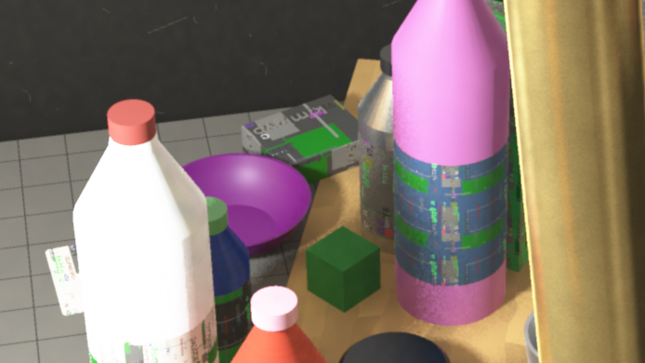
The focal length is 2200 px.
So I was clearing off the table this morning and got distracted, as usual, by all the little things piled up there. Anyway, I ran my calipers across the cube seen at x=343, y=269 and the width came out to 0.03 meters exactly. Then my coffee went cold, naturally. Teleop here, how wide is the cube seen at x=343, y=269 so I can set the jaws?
0.03 meters

